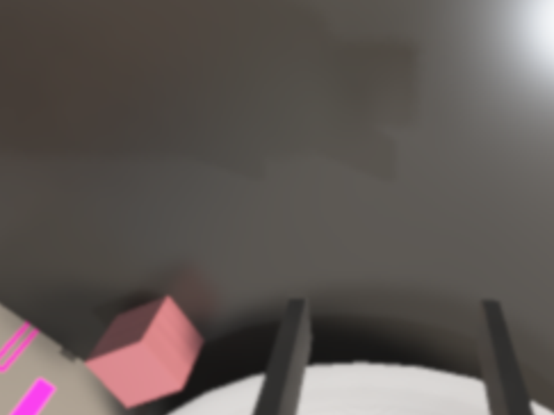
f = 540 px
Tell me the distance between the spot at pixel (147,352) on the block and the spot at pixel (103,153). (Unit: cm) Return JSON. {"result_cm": 6.2}
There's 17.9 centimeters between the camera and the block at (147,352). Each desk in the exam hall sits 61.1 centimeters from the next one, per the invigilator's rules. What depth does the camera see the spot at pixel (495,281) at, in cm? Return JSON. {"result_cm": 16.7}
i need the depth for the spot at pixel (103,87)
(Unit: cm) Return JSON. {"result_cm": 16.1}
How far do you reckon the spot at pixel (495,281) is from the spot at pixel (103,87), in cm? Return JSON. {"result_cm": 13.2}
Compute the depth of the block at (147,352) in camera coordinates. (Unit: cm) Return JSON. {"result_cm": 17.9}
